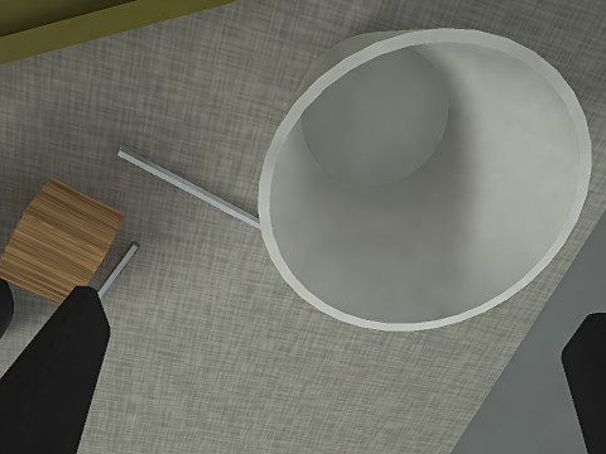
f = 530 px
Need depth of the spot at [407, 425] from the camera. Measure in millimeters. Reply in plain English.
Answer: Its depth is about 304 mm.
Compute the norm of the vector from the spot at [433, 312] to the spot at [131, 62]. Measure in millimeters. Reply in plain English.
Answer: roughly 139 mm
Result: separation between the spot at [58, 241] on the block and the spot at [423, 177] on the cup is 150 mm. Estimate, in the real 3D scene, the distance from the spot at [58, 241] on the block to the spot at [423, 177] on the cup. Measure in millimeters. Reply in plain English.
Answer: You said it's 150 mm.
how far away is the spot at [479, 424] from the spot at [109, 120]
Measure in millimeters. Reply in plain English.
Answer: It comes to 275 mm.
